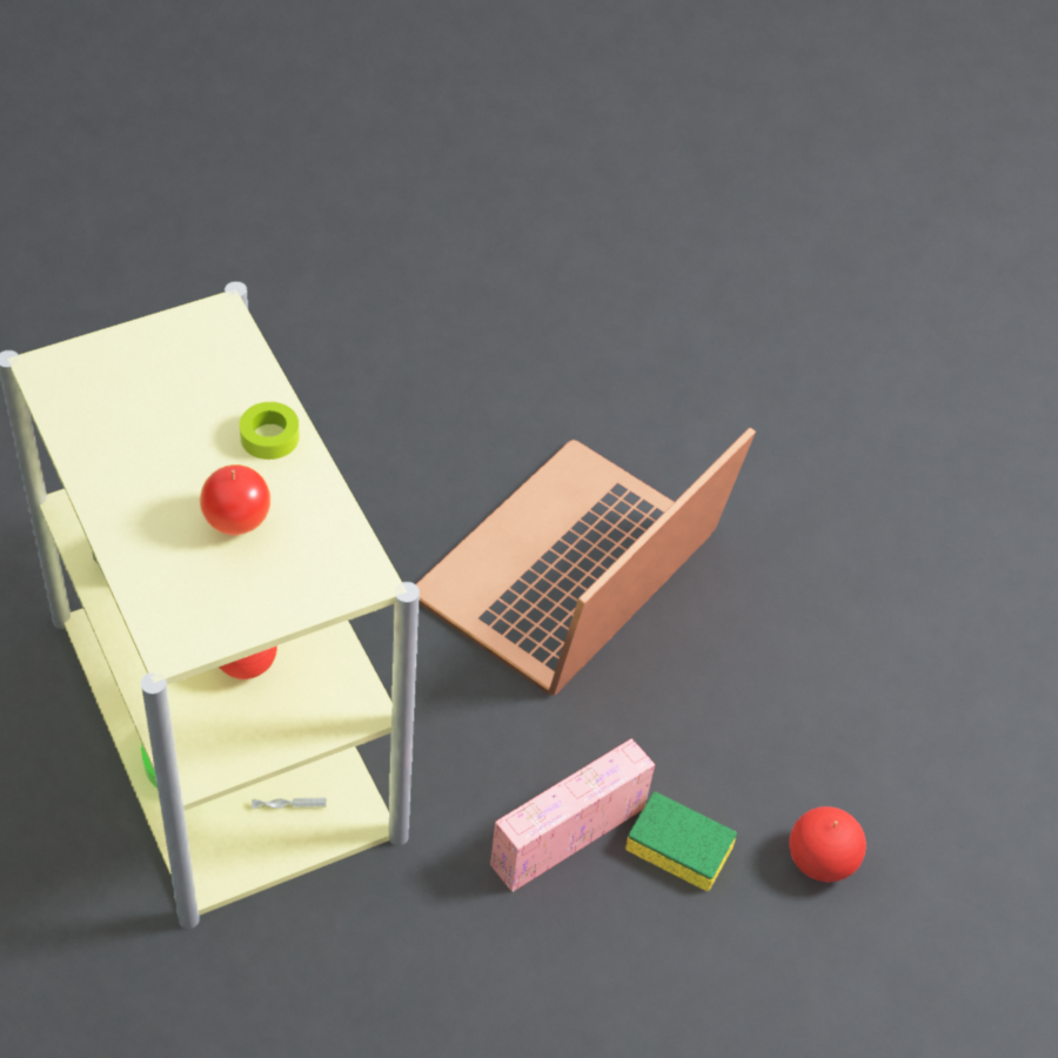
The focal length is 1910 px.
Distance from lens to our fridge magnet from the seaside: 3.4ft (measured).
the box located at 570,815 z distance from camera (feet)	6.2
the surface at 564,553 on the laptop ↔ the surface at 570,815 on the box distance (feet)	1.3
